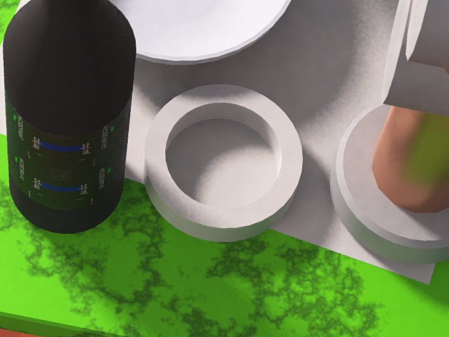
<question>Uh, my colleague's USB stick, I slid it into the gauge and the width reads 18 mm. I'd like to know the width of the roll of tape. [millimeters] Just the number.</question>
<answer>103</answer>
